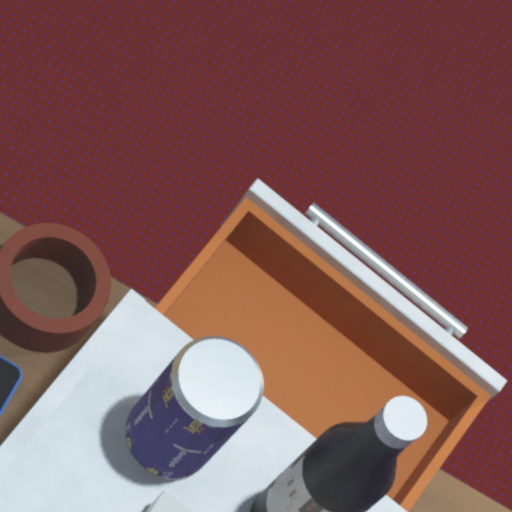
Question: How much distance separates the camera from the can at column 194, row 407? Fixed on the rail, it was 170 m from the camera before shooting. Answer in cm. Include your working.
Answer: 170 m can't be right, so I'll go by the picture.
Actual span ≈ 6.4 cm
Opposite edges: (159, 376), (229, 439)
Apparent span = √((229 − 159)² + (439 − 376)²) = 94 px
Focal length ≈ 2600 px
Depth = focal length × actual span / apparent span = 2600 × 6.4 / 94 = 177.0 cm
